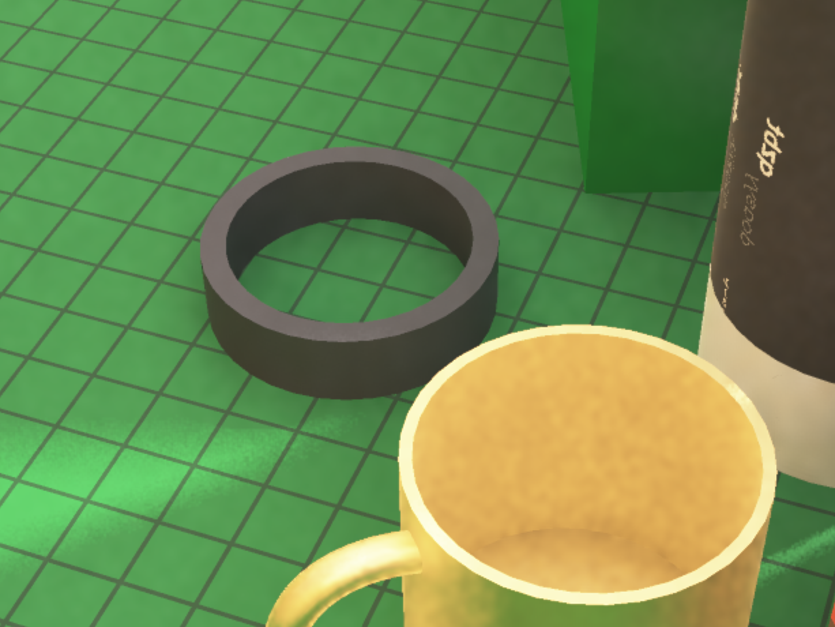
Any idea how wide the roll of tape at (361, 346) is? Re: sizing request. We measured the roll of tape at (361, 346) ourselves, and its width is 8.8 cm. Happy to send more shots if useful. 8.8 cm.
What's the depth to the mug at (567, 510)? 46 cm.
